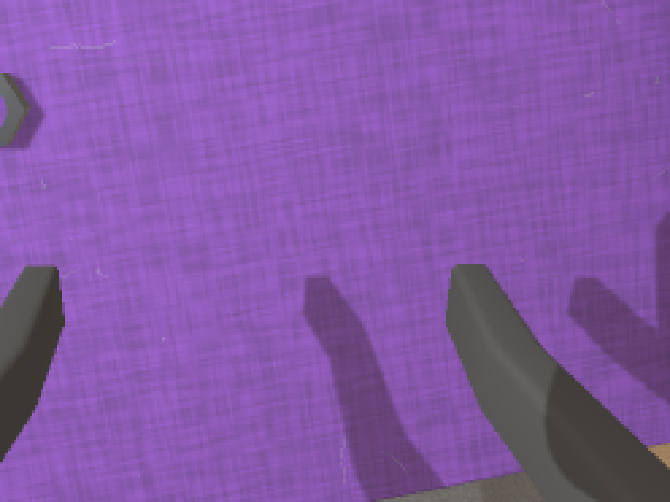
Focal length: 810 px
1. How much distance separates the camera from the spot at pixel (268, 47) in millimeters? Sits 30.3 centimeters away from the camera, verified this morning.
303 mm
